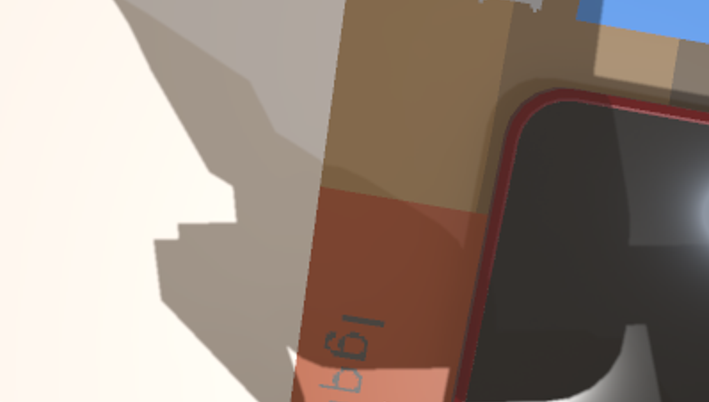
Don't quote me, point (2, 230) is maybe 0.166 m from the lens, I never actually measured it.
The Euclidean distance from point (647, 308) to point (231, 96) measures 0.087 m.
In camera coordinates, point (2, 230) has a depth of 0.151 m.
